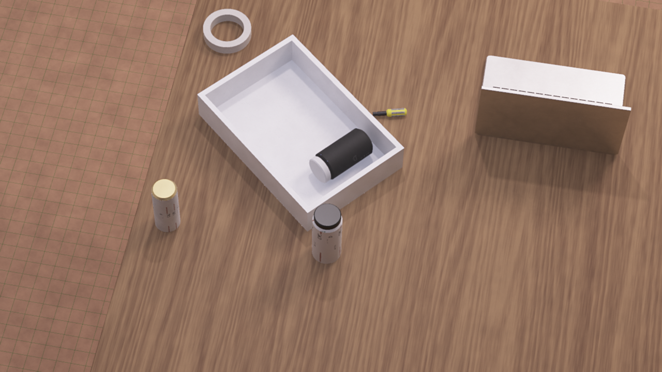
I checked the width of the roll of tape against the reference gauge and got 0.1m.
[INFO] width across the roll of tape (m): 0.1
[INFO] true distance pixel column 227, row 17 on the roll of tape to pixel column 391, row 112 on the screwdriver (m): 0.4
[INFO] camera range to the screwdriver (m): 3.8
